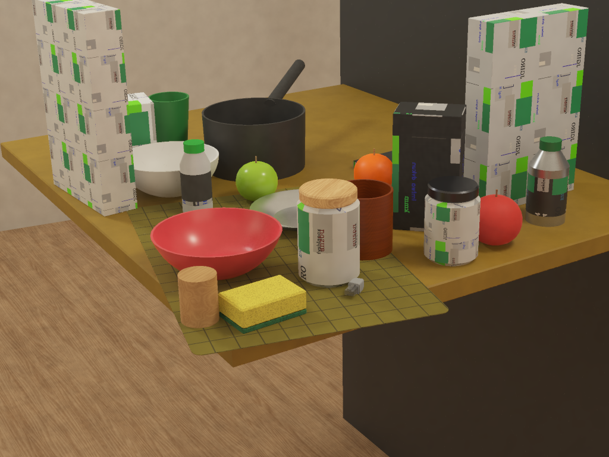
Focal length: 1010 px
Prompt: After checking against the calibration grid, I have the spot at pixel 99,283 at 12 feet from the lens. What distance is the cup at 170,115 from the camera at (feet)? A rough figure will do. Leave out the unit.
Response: 6

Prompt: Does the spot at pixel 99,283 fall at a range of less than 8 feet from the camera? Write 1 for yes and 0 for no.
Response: 0

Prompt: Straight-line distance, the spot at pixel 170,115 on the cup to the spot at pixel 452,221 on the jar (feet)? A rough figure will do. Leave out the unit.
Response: 2

